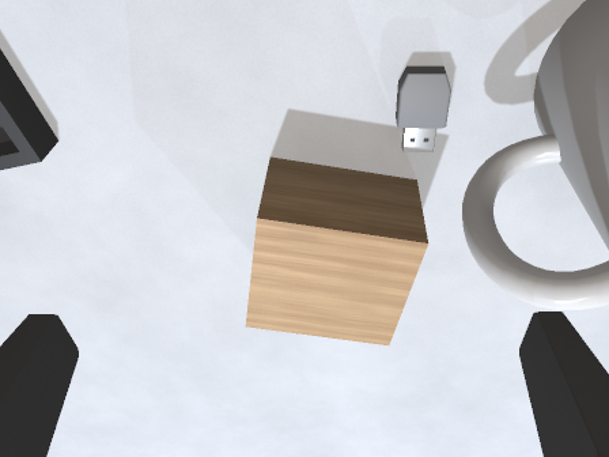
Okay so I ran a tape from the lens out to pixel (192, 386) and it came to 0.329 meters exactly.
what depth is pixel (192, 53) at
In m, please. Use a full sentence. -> Along the camera's viewing axis, pixel (192, 53) is 0.192 meters out.
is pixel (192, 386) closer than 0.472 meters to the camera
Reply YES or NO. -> YES
